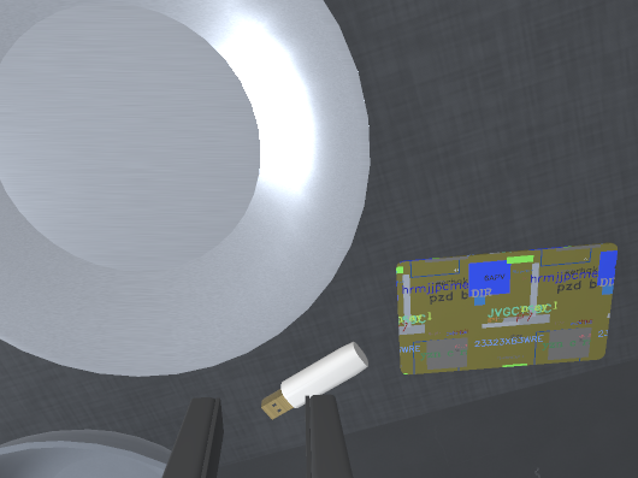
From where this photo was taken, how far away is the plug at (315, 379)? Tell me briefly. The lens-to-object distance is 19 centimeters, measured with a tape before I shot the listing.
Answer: The camera is 19 centimeters from the plug at (315, 379).
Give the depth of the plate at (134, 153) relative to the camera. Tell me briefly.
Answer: 16.5 centimeters from the camera.
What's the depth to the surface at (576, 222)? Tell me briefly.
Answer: 17.8 centimeters from the camera.
